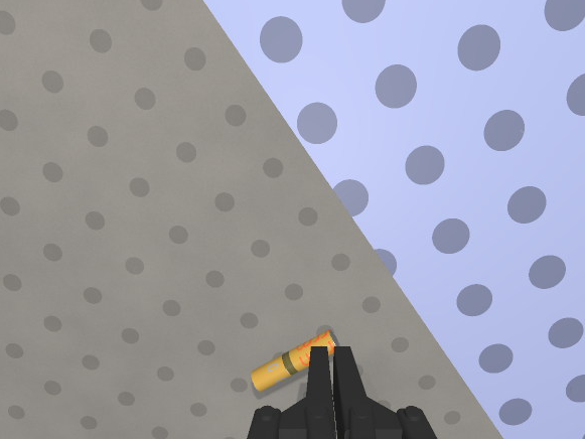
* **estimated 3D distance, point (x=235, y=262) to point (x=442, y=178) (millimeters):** 99
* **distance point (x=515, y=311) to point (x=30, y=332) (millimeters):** 232
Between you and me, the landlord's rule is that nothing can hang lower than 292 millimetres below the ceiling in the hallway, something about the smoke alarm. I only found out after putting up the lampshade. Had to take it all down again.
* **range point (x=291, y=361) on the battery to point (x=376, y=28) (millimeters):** 147
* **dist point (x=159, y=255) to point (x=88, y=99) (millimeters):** 71
